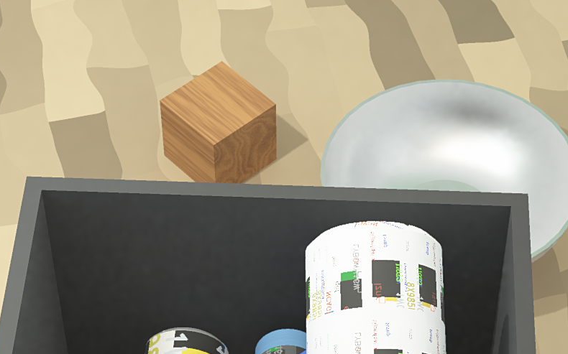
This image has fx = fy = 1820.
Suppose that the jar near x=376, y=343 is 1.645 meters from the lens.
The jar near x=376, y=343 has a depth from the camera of 1.645 meters.
